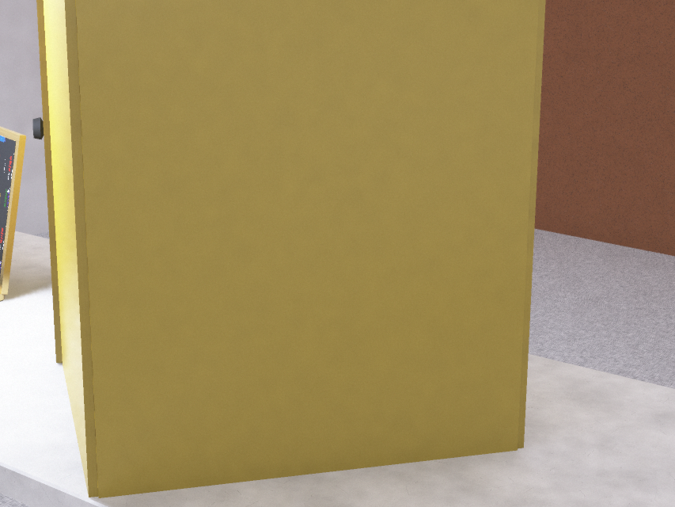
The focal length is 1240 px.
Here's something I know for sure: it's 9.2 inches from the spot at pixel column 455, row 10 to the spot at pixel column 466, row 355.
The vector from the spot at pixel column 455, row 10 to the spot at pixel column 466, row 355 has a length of 9.2 inches.
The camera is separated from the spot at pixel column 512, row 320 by 33.7 inches.
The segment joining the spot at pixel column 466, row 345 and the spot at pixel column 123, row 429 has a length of 9.4 inches.
